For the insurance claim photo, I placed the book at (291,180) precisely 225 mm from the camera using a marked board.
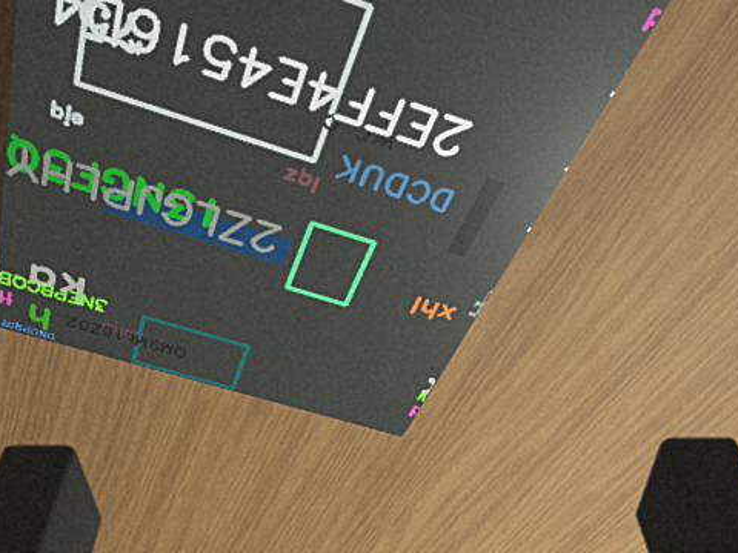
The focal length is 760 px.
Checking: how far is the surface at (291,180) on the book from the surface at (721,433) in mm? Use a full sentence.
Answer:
Measured in 3D, the distance from the surface at (291,180) on the book to the surface at (721,433) is 231 mm.
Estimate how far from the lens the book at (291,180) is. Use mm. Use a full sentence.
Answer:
The book at (291,180) is at a depth of 225 mm.
